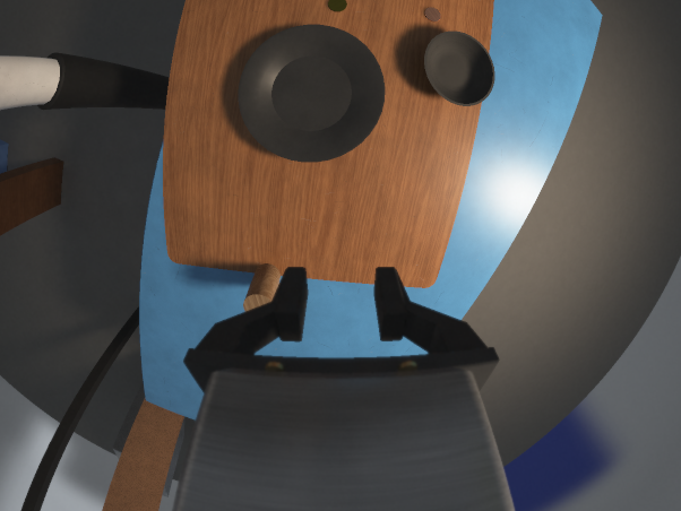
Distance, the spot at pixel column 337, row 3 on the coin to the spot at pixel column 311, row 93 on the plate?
Roughly 11.9cm

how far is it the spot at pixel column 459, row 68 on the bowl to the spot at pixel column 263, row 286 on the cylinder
Roughly 35.6cm

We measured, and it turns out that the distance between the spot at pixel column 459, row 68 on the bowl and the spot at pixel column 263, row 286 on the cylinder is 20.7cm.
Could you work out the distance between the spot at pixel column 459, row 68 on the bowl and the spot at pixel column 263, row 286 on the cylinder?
20.7cm

